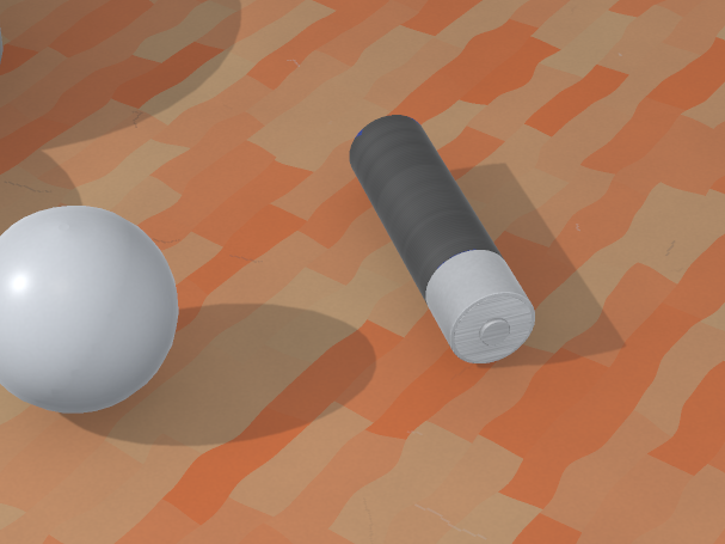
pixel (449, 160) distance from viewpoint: 428 mm
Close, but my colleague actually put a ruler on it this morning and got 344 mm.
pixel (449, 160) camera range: 344 mm
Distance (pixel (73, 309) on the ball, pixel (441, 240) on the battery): 64 mm
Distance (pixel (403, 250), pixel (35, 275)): 67 mm
